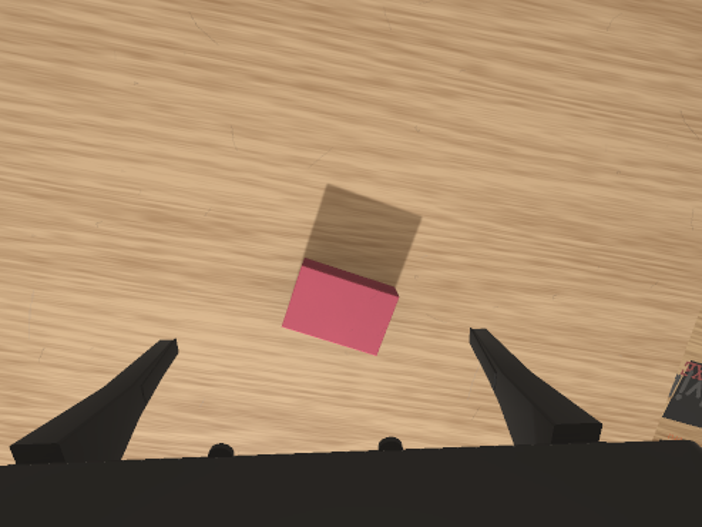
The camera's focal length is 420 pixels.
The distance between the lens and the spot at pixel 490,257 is 234 mm.
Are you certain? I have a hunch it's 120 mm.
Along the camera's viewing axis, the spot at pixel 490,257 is 234 mm out.
